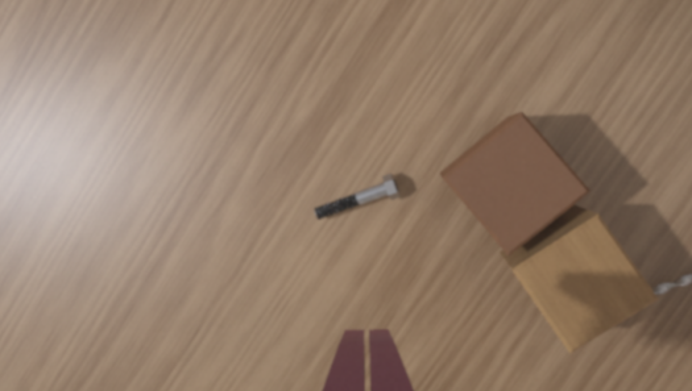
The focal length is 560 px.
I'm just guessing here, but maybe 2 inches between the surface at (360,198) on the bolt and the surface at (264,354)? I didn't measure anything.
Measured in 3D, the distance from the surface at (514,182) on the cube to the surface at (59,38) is 8 inches.
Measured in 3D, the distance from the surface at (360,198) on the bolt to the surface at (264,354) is 3 inches.
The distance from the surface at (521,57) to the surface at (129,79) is 7 inches.
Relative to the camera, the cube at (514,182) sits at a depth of 8 inches.
